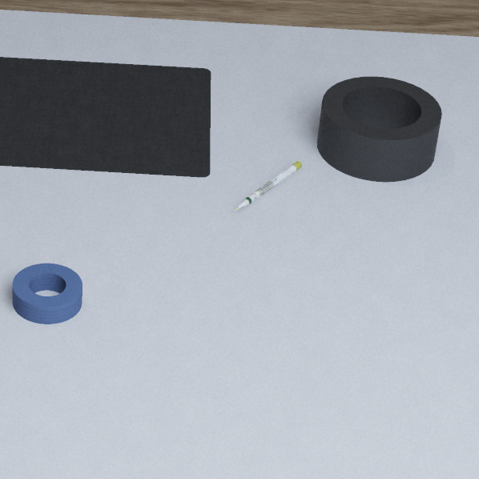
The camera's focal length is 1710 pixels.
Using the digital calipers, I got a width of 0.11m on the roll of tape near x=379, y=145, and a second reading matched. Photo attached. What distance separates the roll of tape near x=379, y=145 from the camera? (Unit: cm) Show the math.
Real size ≈ 11.0 cm, as given
Opposite edges: (320, 119), (437, 139)
Apparent size = √((437 − 320)² + (139 − 119)²) = 119 px
Distance from the camera = focal length × real size ÷ apparent size = 1710 × 11.0 ÷ 119 = 158.1 cm
